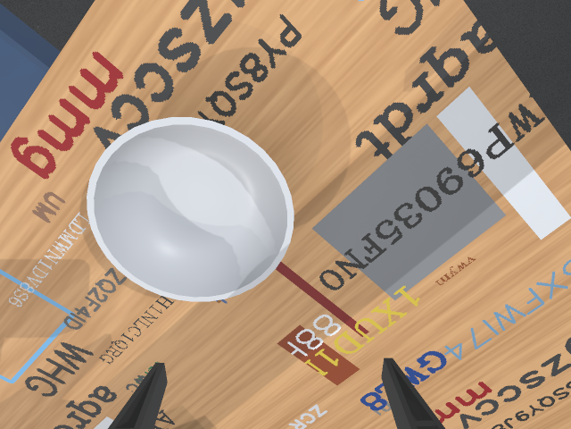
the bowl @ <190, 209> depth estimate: 19.3 cm
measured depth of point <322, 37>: 16.4 cm
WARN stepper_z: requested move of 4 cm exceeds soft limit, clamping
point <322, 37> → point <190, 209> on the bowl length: 10.2 cm
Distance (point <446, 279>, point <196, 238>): 14.5 cm
